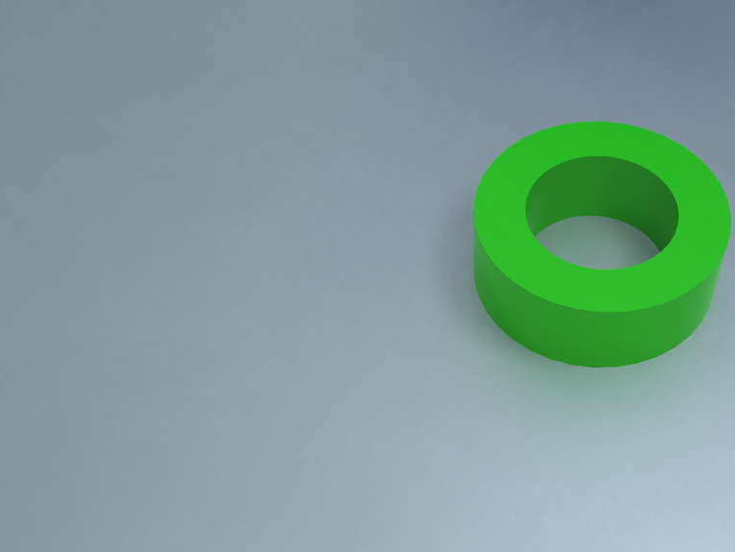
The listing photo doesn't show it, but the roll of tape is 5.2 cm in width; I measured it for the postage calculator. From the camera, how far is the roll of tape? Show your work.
Actual span = 5.2 cm (your figure)
Opposite edges: (474, 244), (727, 244)
Span in pixels = 727 - 474 = 253 px
Focal length ≈ 1130 px
Distance from the camera = focal length * actual span / span in pixels = 1130 * 5.2 / 253 = 23.2 cm
